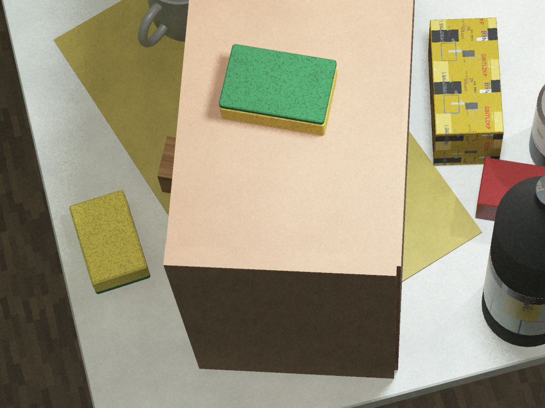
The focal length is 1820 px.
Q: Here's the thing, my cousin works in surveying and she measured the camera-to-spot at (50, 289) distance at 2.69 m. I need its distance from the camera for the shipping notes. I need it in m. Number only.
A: 2.69
